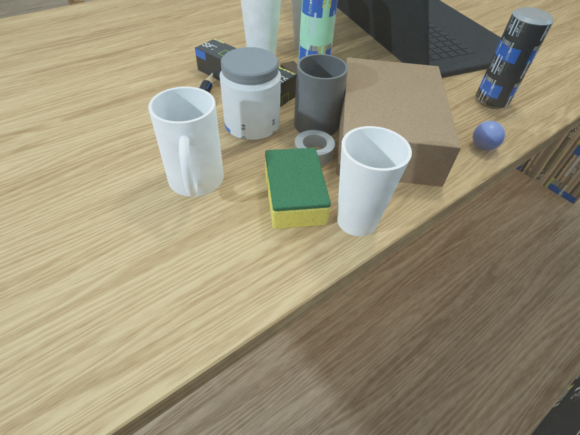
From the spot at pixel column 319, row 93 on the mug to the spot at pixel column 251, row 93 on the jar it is 87 millimeters.
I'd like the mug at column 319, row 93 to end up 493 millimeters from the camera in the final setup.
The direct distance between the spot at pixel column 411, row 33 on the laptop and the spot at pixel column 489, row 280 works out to 875 millimeters.
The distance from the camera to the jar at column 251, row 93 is 471 millimeters.
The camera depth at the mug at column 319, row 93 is 489 millimeters.
